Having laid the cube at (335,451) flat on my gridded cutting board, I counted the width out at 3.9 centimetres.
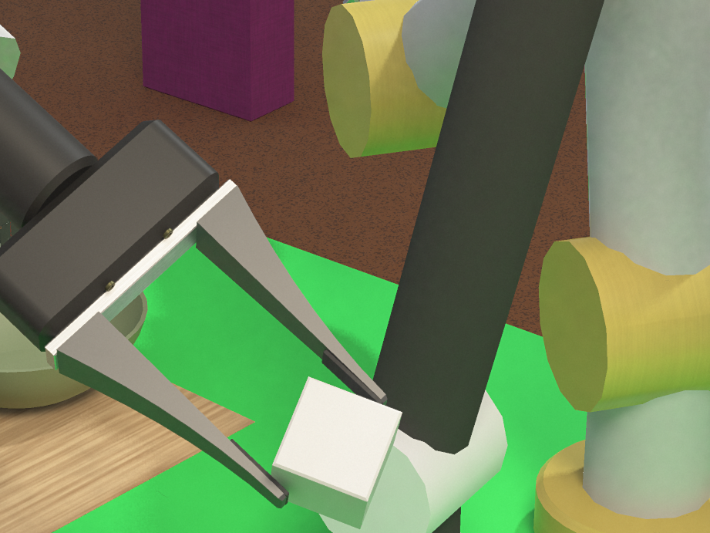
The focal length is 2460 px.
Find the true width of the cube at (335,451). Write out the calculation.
True size ≈ 3.9 cm, as given
No estimate is needed, so the answer is 3.9 cm.
